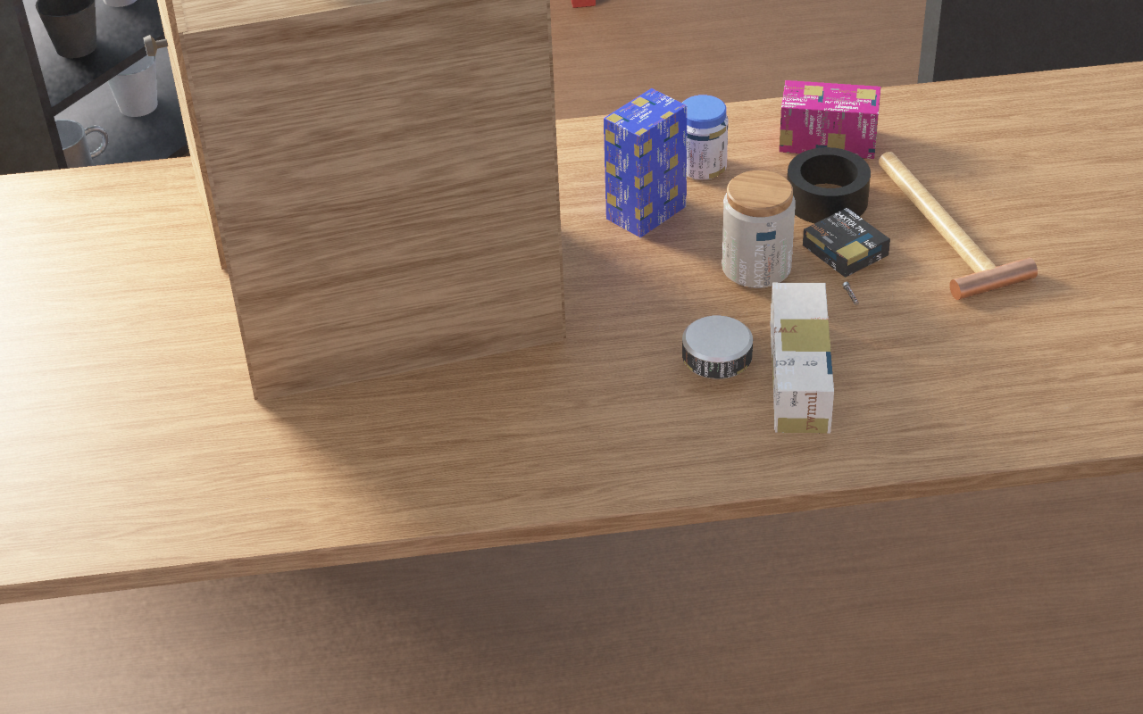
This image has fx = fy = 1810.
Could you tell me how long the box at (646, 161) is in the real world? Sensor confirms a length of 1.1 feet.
1.1 feet.
